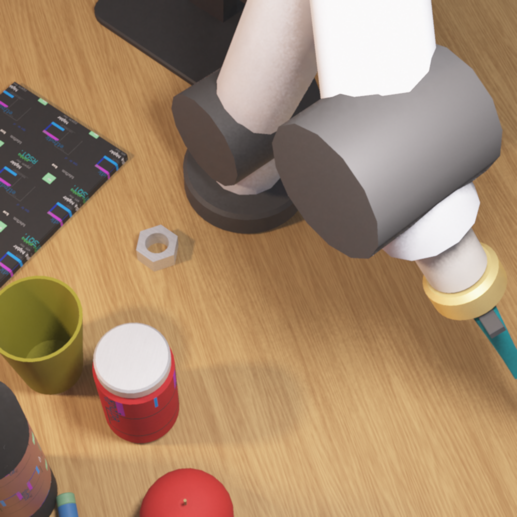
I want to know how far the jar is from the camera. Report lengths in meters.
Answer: 0.825
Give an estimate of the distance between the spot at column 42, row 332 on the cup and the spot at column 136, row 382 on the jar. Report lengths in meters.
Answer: 0.174
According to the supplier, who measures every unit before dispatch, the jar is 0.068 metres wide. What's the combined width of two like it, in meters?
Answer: 0.136
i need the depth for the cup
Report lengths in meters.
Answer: 0.964
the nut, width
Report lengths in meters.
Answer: 0.041
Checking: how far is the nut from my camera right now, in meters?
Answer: 1.032
